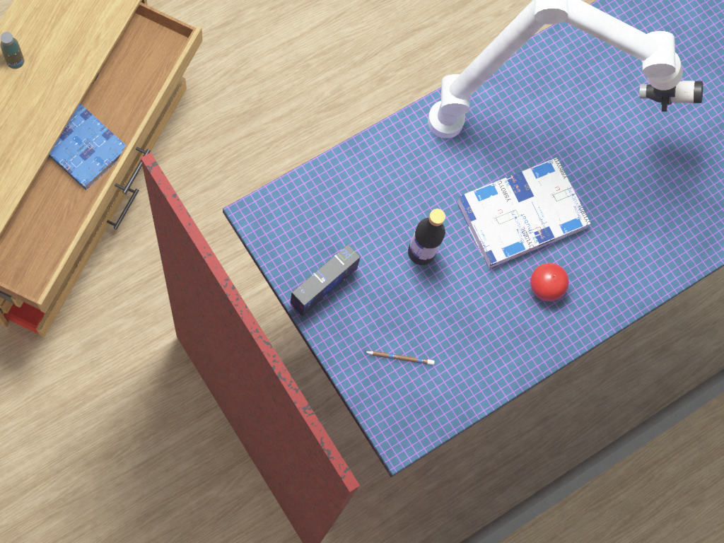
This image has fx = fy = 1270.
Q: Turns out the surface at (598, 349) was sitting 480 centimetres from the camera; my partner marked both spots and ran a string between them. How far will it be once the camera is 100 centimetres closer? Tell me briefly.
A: That would be 380 centimetres.
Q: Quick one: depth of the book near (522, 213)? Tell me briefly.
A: 366 centimetres.
